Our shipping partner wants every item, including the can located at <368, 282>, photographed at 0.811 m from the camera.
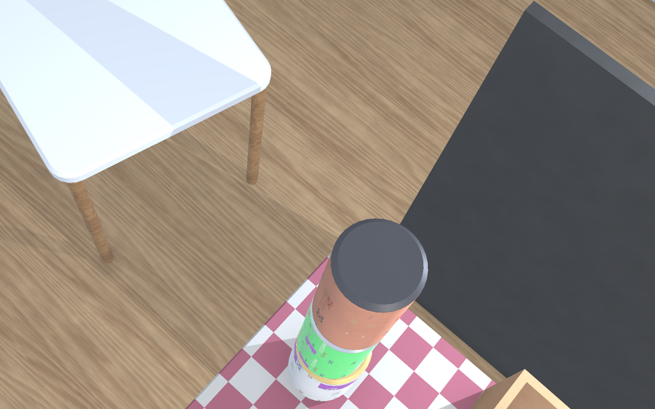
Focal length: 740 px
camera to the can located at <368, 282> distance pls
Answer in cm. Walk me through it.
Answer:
True size ≈ 6.2 cm
Opposite edges: (331, 253), (402, 314)
Apparent size = sqrt((402 - 331)^2 + (314 - 253)^2) = 94 px
Depth = focal length * true size / apparent size = 740 * 6.2 / 94 = 48.8 cm
